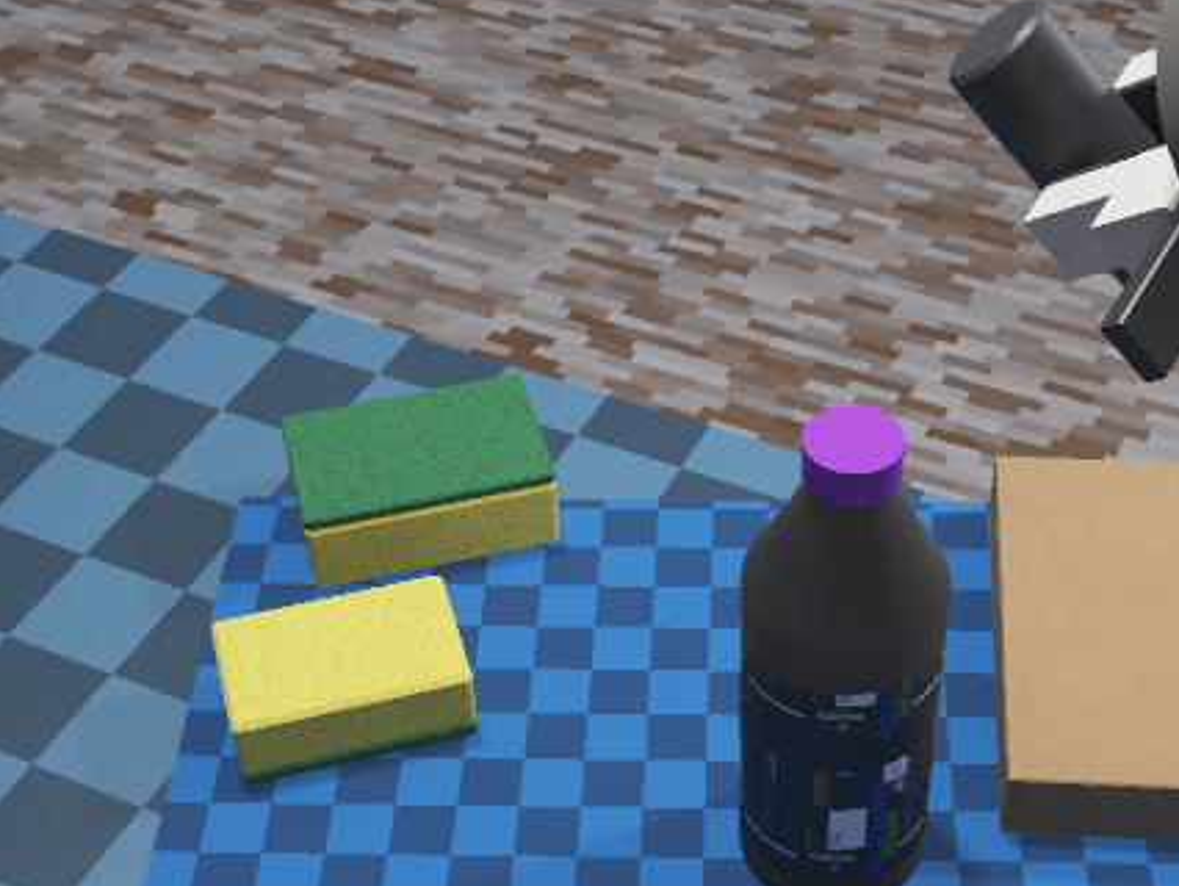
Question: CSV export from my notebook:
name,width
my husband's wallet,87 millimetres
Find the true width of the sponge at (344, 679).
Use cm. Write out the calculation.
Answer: Distance ≈ 77.7 cm
Opposite edges: (328, 600), (363, 757)
Apparent span = √((363 - 328)² + (757 - 600)²) = 161 px
Focal length ≈ 2130 px
True span = distance × apparent span / focal length = 77.7 × 161 / 2130 = 5.9 cm
